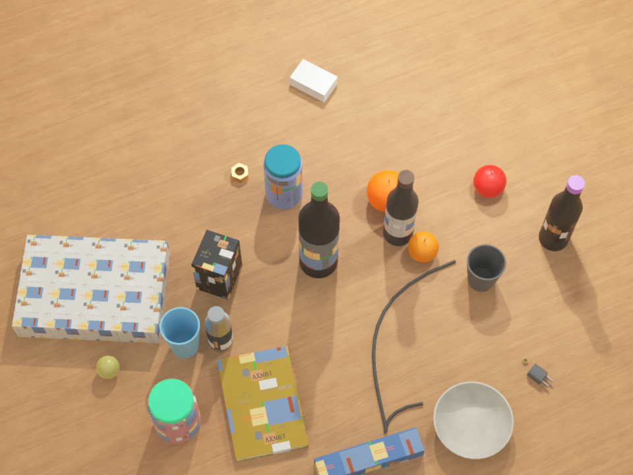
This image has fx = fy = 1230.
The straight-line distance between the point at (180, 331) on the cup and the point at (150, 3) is 0.77 m.
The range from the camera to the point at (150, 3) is 2.67 m.
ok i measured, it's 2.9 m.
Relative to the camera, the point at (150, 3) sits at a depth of 2.9 m.
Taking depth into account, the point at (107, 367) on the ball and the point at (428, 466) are 0.67 m apart.
